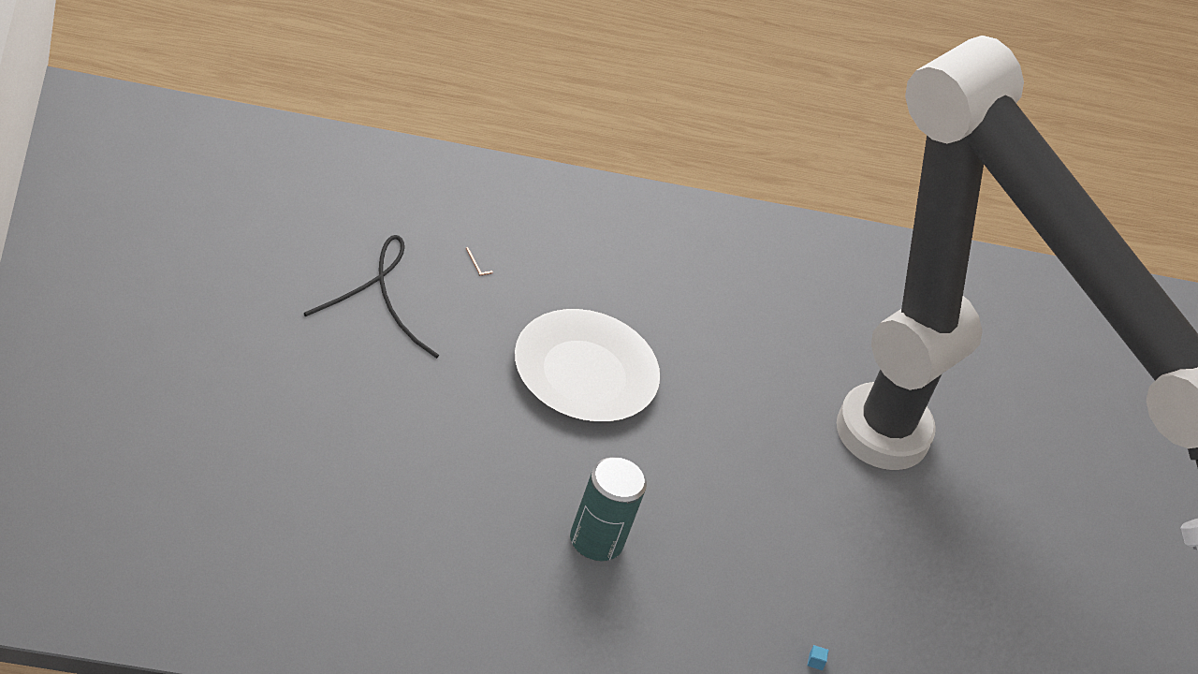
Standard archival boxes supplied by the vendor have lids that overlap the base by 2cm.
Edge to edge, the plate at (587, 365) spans 18cm.
